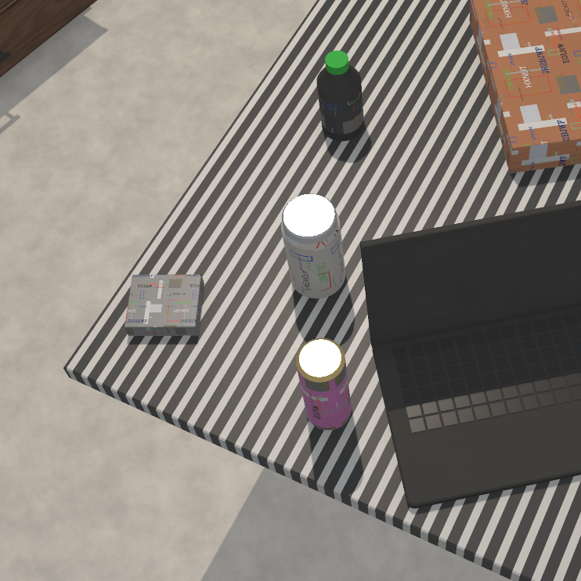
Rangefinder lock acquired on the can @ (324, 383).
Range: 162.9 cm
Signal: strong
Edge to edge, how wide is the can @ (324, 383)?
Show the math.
Distance from the camera ≈ 162.9 cm (from the question)
Edges: (301, 387), (348, 380)
Size in pixels = √((348 - 301)² + (387 - 380)²) = 48 px
Focal length ≈ 1100 px
Actual size = distance from the camera × size in pixels / focal length = 162.9 × 48 / 1100 = 7.1 cm
